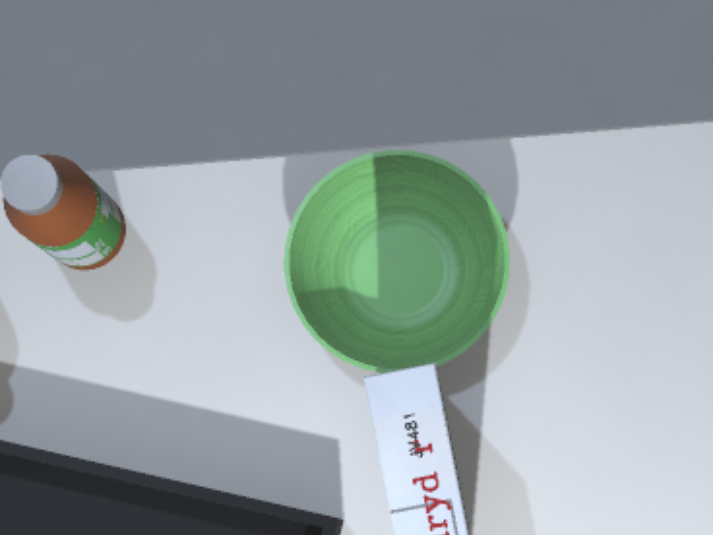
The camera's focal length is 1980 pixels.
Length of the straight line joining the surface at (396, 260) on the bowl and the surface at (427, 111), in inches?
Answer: 37.5 inches
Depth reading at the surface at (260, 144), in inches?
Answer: I'd estimate 83.8 inches.
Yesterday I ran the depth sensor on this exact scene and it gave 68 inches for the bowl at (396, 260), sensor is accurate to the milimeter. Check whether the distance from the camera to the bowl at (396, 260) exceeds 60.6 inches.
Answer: yep
